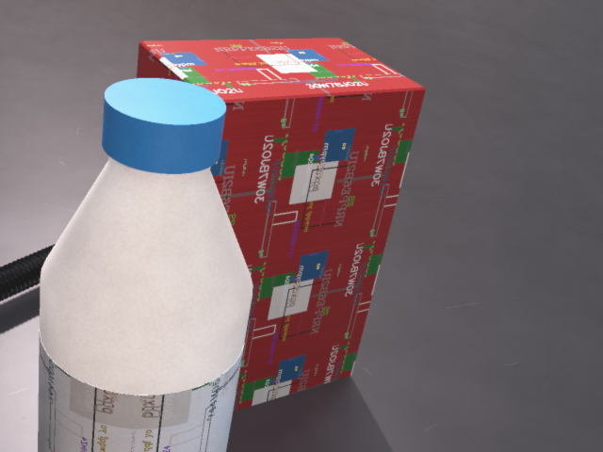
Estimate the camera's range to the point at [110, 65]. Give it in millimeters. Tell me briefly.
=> Looks like 711 mm.
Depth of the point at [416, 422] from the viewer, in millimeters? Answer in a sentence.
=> The camera is 372 mm from the point at [416, 422].
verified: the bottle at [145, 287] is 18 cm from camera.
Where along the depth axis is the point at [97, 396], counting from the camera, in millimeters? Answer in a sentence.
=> That's 190 mm.
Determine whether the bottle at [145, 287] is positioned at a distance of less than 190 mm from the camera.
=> Yes.
